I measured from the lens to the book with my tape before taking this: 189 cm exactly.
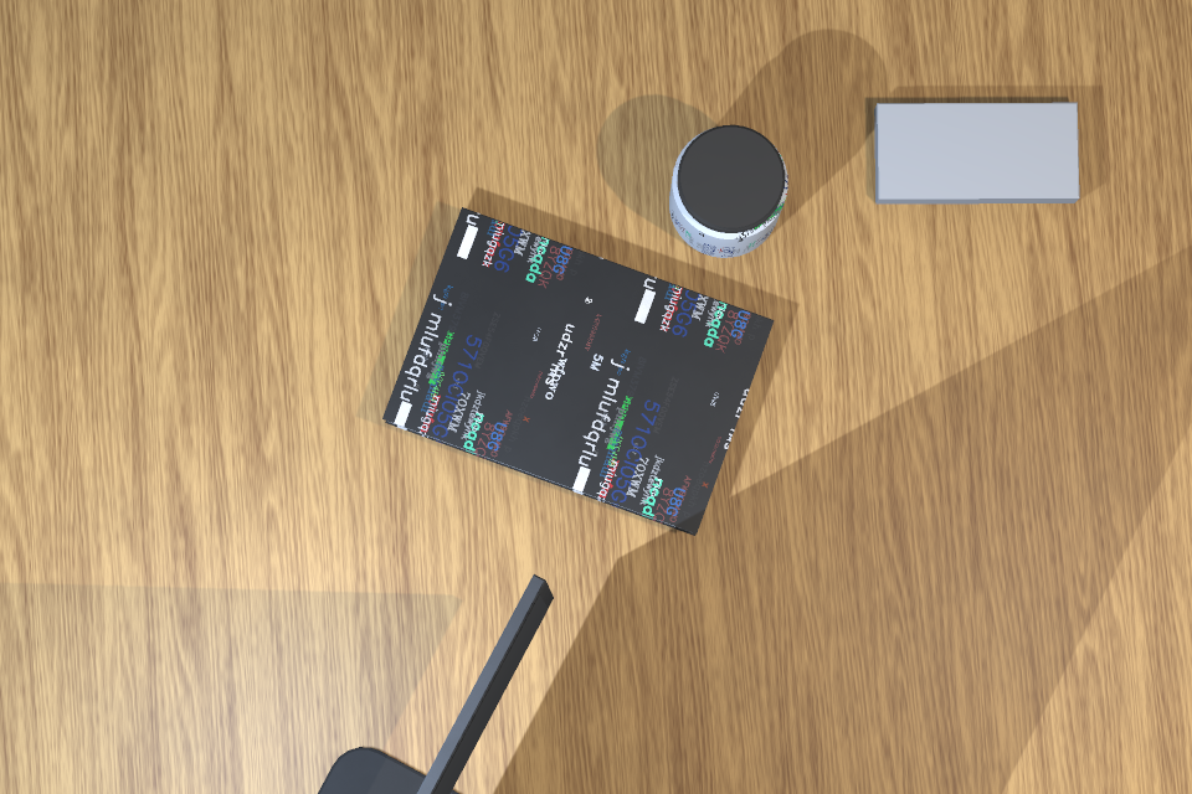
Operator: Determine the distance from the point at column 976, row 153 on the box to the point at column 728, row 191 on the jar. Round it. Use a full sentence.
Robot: The segment joining the point at column 976, row 153 on the box and the point at column 728, row 191 on the jar has a length of 20 cm.
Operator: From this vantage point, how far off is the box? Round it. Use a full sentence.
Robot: The distance between the lens and the box is 191 cm.
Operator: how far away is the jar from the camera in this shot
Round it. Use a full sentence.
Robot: Along the camera's viewing axis, the jar is 183 cm out.
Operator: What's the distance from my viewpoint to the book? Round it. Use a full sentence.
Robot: The camera sees the book at a depth of 189 cm.
